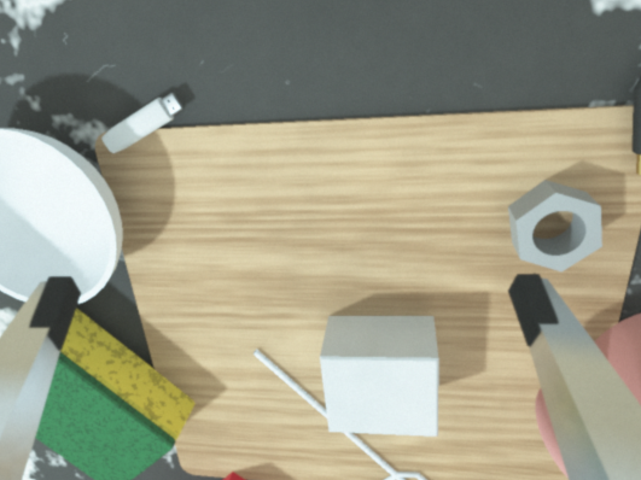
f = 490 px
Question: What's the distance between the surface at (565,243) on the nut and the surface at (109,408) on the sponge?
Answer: 24cm.

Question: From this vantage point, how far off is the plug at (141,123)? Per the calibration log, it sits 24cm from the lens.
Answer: 24cm.

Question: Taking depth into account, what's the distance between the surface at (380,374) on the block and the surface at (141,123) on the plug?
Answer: 17cm.

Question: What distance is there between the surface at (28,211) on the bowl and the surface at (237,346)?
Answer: 14cm.

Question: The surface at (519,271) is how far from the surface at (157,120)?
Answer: 20cm.

